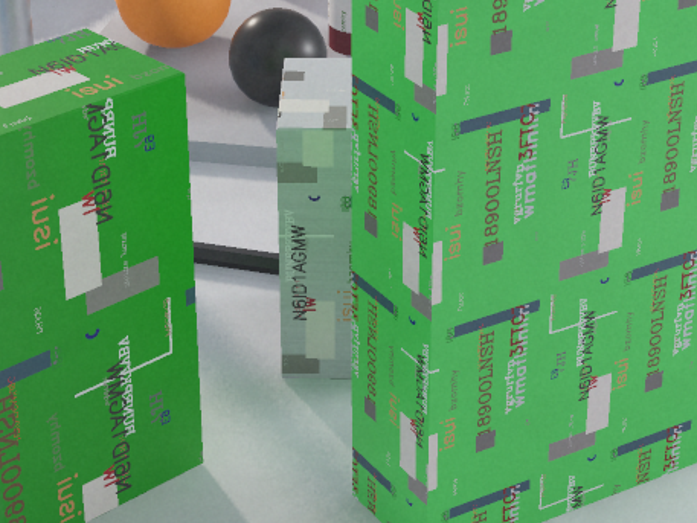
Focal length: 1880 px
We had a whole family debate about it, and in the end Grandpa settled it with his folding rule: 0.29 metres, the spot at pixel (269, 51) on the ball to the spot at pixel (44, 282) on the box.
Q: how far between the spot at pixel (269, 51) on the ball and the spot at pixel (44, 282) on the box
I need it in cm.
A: 29 cm
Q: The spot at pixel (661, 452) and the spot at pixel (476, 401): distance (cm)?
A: ~8.4 cm
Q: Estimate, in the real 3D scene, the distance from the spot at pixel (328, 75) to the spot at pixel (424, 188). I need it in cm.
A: ~14.9 cm
